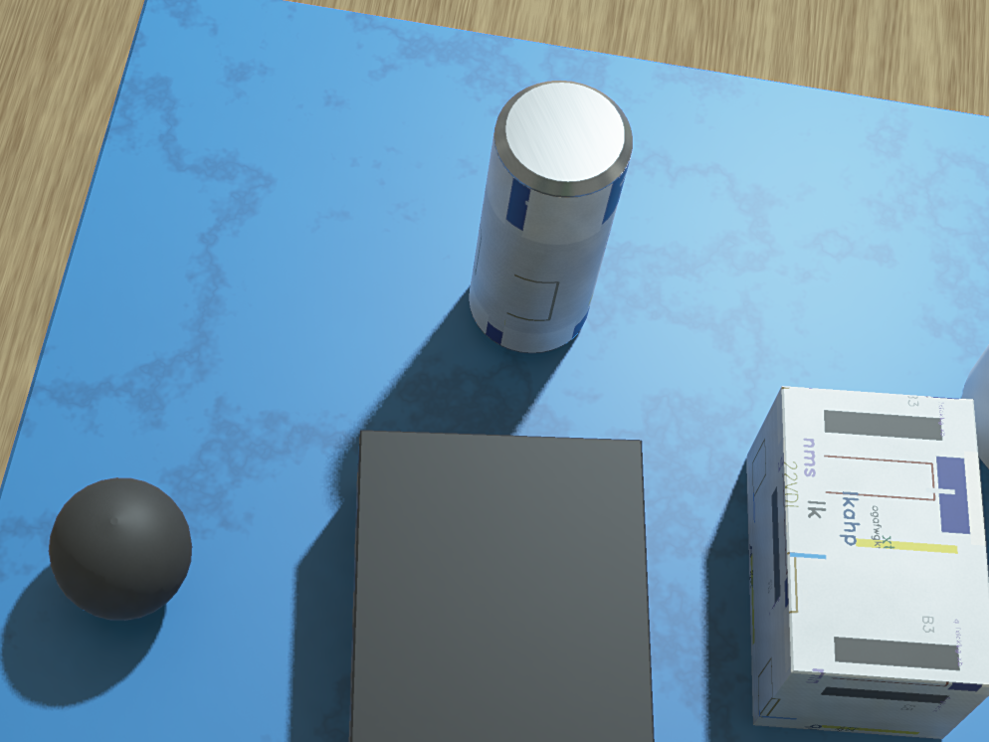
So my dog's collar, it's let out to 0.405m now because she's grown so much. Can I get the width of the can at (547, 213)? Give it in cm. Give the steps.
Distance from the camera ~ 74.3 cm
Endpoints: (483, 201), (609, 232)
Span in pixels = sqrt((609 - 483)**2 + (232 - 201)**2) = 130 px
Focal length ~ 1880 px
Real span = distance from the camera * span in pixels / focal length = 74.3 * 130 / 1880 = 5.1 cm
